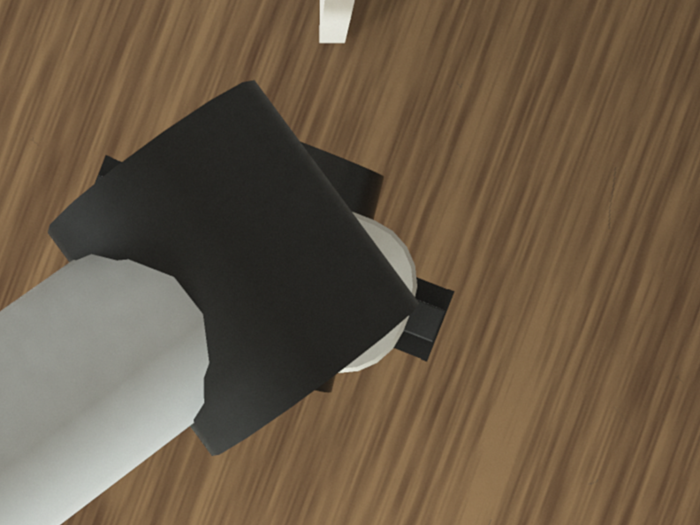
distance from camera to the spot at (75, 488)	43.1 cm
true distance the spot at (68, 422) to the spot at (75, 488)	1.8 cm
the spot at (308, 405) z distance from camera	100.4 cm
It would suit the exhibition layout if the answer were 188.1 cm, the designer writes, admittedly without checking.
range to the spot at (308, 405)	100.4 cm
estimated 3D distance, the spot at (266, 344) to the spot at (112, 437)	4.3 cm
